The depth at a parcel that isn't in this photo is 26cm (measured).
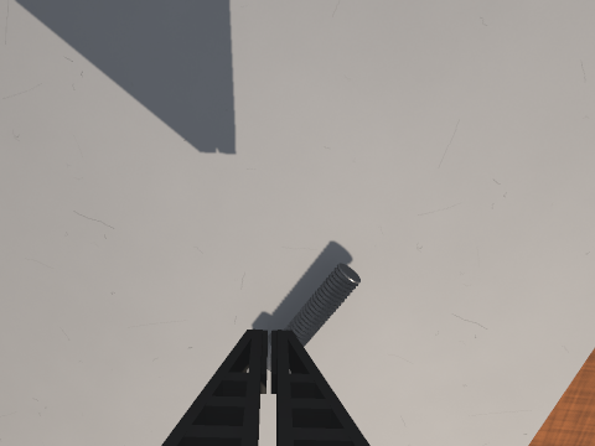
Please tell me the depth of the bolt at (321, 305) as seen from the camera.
Around 18.3cm.
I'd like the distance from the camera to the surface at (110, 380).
21.5cm or so.
